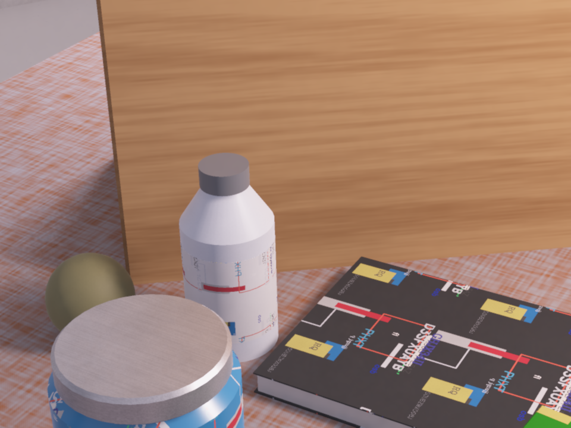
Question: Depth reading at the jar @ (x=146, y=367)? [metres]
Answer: 0.528 meters

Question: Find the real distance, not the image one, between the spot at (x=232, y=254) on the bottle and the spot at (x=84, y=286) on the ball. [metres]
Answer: 0.098 meters

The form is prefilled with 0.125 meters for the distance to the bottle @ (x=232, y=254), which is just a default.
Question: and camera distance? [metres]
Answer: 0.699 meters

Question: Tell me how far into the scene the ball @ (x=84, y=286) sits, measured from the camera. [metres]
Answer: 0.728 meters

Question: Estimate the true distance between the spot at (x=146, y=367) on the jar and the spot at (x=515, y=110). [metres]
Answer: 0.361 meters

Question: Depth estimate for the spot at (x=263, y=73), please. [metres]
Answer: 0.75 meters

